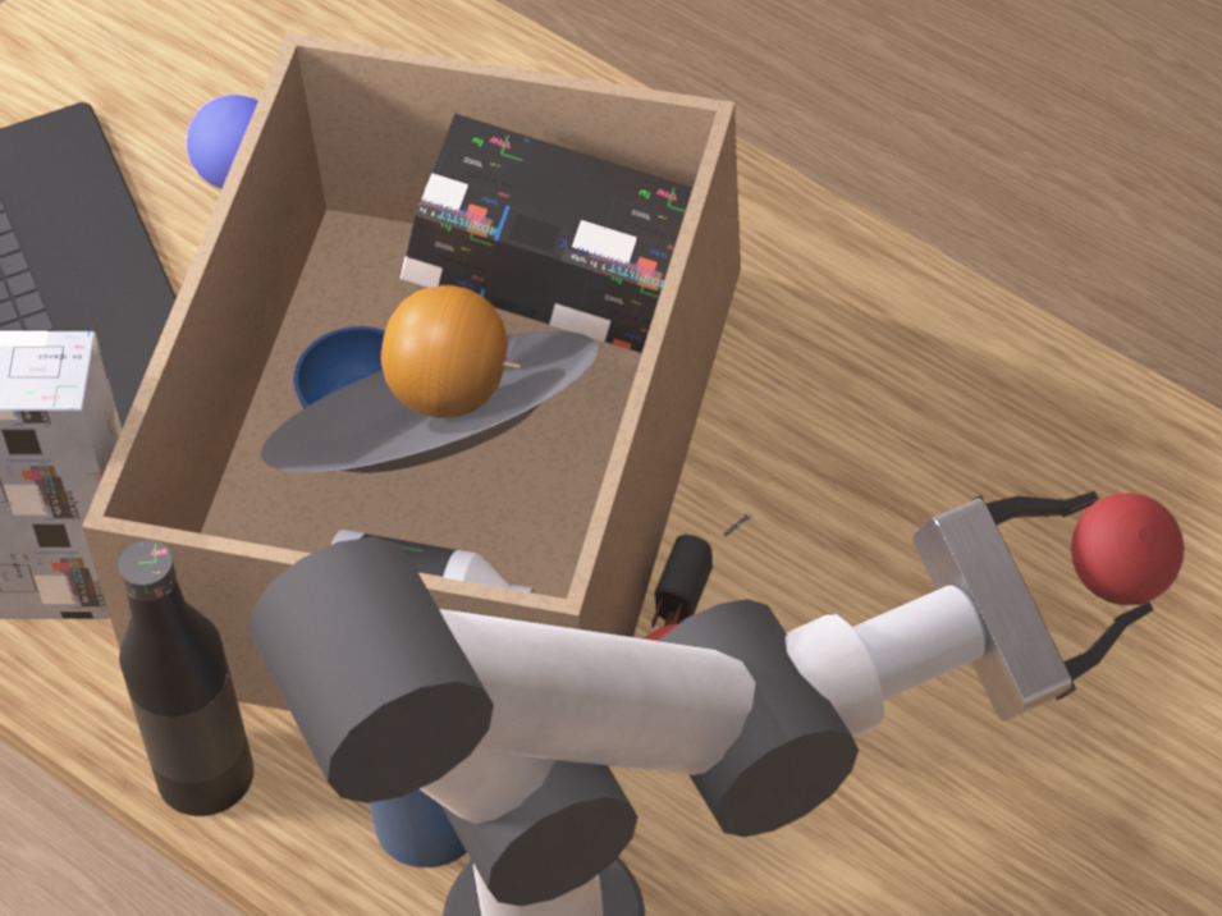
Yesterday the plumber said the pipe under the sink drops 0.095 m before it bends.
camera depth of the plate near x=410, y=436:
2.18 m.
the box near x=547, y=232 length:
0.16 m.
